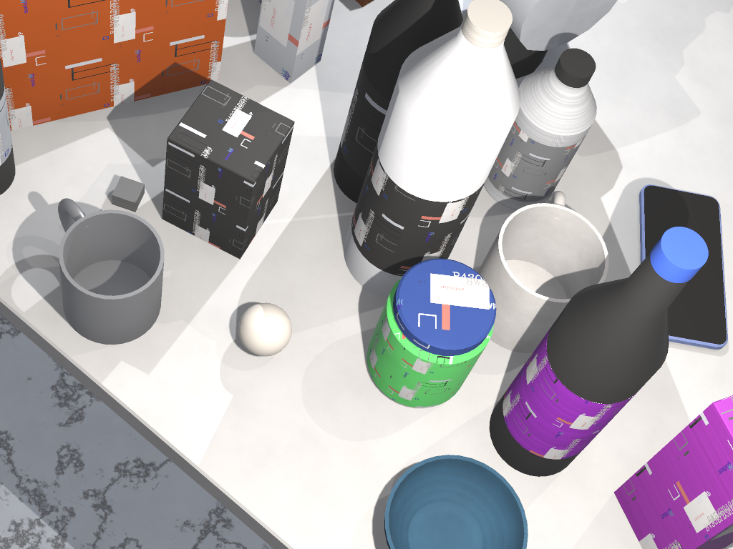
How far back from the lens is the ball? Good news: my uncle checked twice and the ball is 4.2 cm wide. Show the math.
True span ≈ 4.2 cm (from the question)
Opposite edges: (238, 329), (291, 329)
Span in pixels = 291 - 238 = 53 px
Focal length ≈ 1190 px
Distance = focal length × true span / span in pixels = 1190 × 4.2 / 53 = 94.3 cm
